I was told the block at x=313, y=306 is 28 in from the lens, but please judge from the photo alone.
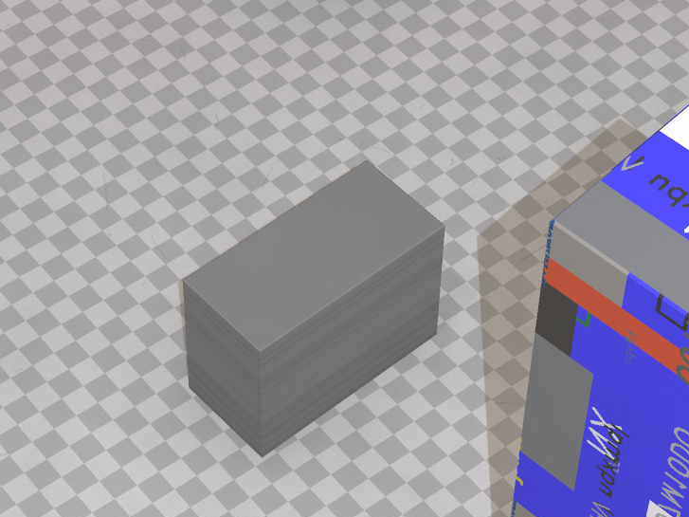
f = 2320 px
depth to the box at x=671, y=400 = 25 in
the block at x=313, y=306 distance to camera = 31 in
